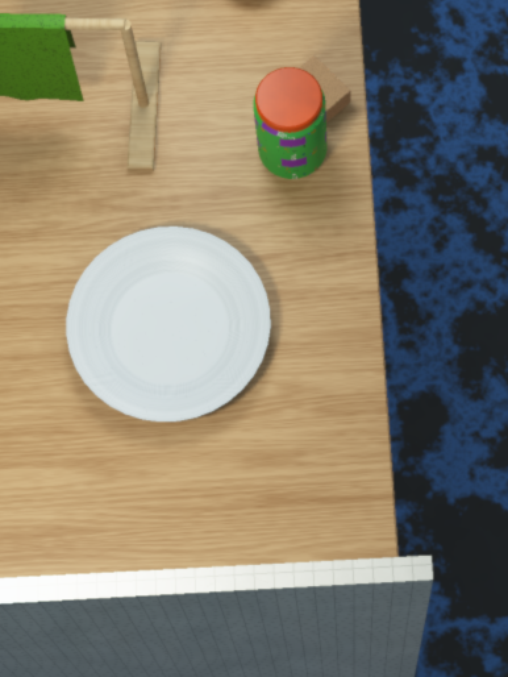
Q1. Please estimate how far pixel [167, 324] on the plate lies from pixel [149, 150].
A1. Around 0.21 m

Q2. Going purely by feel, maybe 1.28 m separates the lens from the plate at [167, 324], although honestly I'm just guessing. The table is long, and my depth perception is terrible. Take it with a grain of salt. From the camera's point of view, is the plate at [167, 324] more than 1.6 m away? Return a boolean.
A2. True

